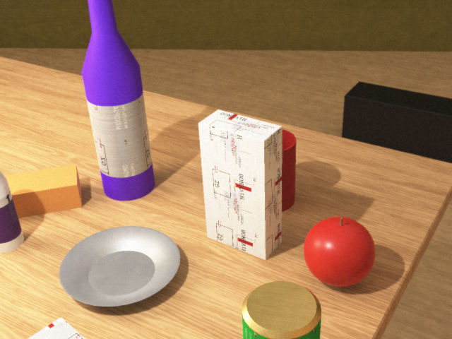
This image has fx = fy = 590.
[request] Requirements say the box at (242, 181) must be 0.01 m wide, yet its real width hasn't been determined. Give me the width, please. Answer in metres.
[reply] 0.095 m or so.
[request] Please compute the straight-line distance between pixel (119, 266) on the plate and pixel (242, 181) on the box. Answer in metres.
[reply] Just about 0.185 m.
